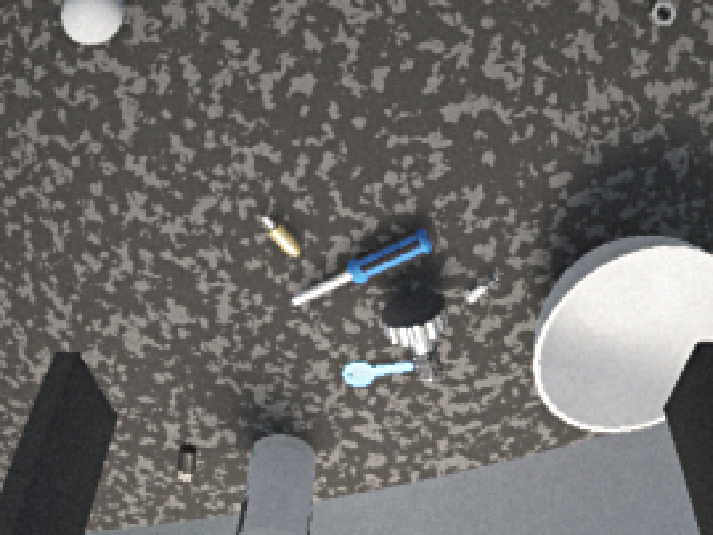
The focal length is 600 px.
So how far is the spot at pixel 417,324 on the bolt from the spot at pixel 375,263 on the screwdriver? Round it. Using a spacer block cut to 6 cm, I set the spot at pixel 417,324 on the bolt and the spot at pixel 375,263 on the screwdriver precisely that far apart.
According to the information above, 6 cm.
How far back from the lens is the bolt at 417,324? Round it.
The camera is 48 cm from the bolt at 417,324.
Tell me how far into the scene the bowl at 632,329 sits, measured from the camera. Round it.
Depth: 53 cm.
